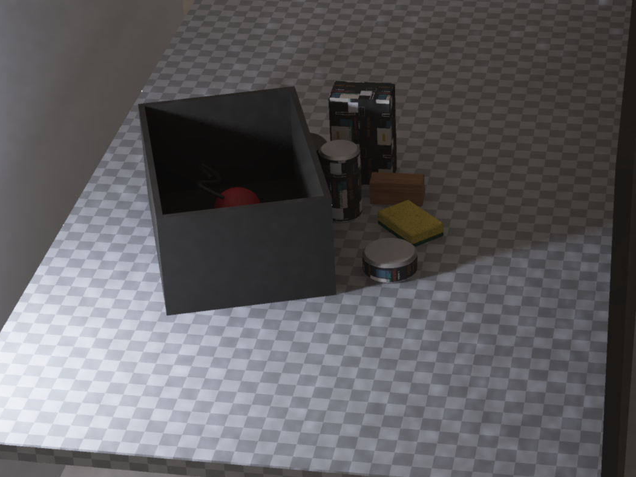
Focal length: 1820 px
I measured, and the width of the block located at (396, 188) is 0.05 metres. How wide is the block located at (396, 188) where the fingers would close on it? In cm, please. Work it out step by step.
Real size = 5.0 cm (as stated)
No estimate is needed, so the answer is 5.0 cm.
